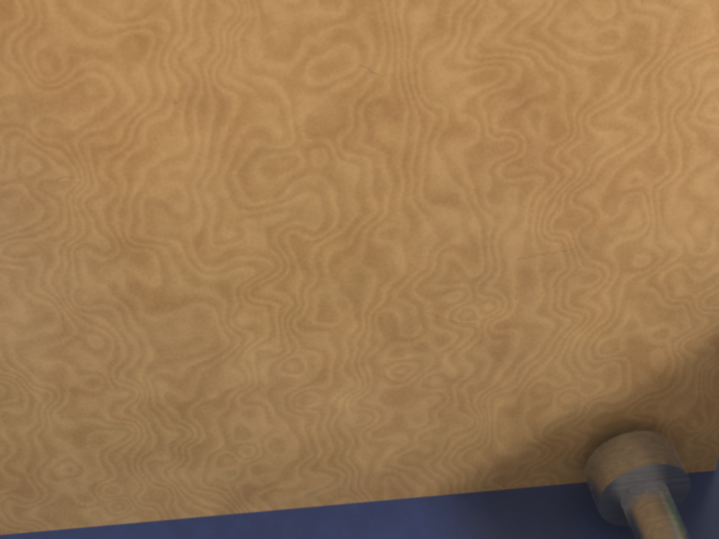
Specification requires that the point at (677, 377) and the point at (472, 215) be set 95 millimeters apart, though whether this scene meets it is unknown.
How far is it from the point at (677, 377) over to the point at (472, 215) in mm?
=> 100
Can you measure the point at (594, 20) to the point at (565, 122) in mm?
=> 30
